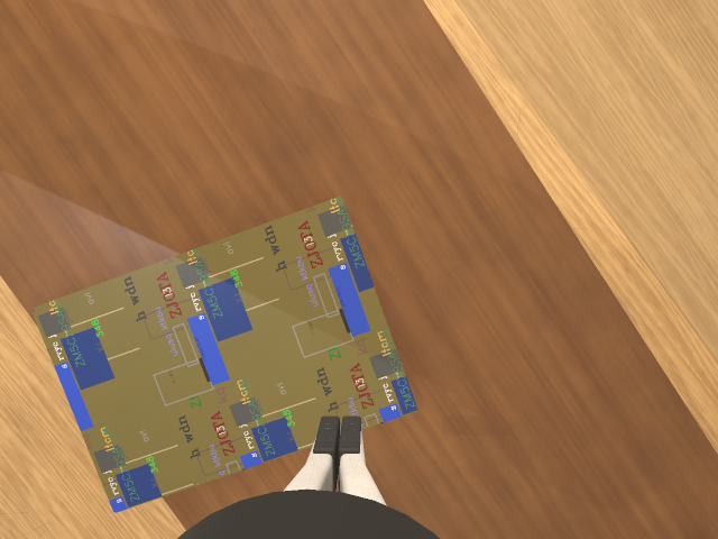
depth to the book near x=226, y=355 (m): 0.26
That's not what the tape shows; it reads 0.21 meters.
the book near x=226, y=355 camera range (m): 0.21
